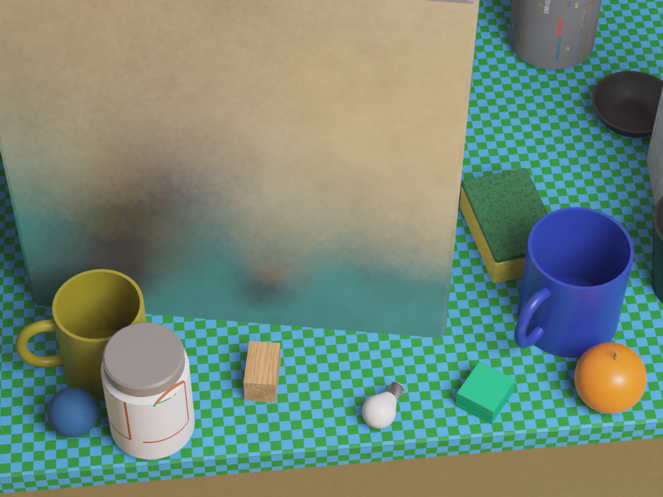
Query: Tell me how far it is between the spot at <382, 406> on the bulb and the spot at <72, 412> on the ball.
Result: approximately 0.26 m
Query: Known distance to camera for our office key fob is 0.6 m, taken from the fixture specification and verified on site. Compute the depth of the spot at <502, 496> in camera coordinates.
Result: approximately 2.15 m
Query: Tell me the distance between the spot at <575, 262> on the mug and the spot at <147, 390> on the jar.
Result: approximately 0.43 m
